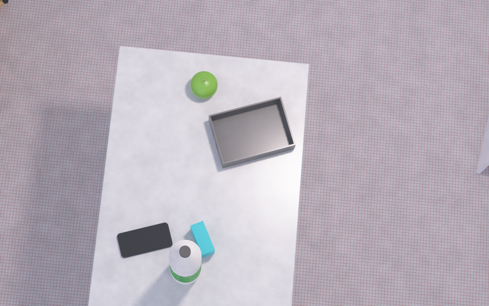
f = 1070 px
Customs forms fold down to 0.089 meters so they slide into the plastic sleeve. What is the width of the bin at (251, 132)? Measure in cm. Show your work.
Distance from the camera ≈ 316.3 cm
Edge pixels: (245, 106), (259, 158)
Size in pixels = sqrt((259 - 245)^2 + (158 - 106)^2) = 54 px
Real size = distance from the camera * size in pixels / focal length = 316.3 * 54 / 1070 = 16.0 cm
